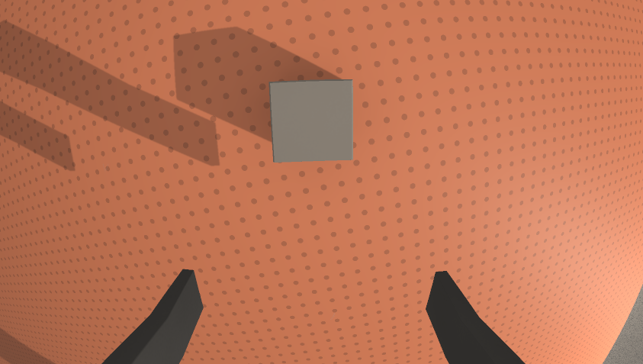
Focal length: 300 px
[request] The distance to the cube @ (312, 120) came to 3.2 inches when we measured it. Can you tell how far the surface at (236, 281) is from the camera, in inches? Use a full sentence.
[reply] The camera sees the surface at (236, 281) at a depth of 4.9 inches.
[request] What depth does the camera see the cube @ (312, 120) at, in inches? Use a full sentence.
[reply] The distance between the lens and the cube @ (312, 120) is 3.2 inches.
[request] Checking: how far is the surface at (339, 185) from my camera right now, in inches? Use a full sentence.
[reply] The range from the camera to the surface at (339, 185) is 4.4 inches.
